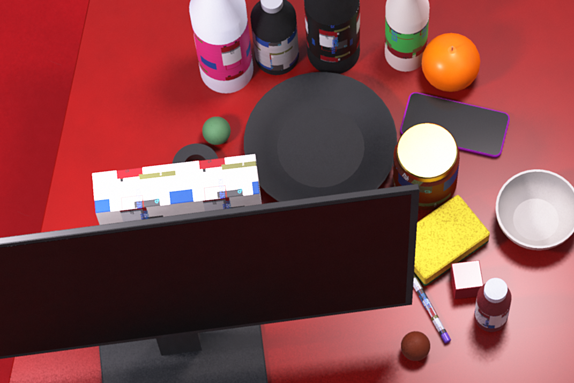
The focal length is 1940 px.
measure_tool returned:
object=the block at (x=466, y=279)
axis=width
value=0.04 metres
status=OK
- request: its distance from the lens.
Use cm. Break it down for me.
Actual span = 4.0 cm (from the question)
Opposite edges: (452, 281), (482, 277)
Apparent span = √((482 - 452)² + (281 - 277)²) = 30 px
Depth = focal length · actual span / apparent span = 1940 · 4.0 / 30 = 258.7 cm
